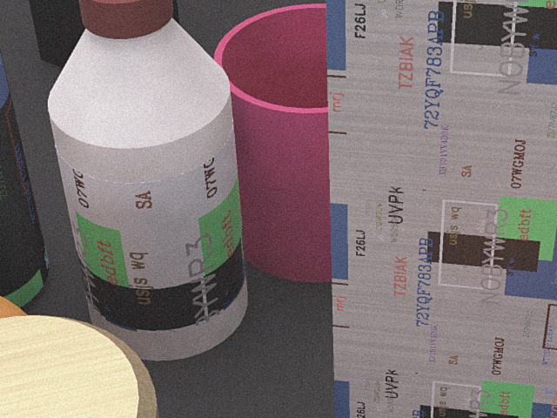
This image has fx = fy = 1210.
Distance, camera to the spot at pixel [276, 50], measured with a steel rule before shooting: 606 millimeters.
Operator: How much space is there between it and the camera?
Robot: 606 millimeters.
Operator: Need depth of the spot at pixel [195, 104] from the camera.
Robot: 485 millimeters.
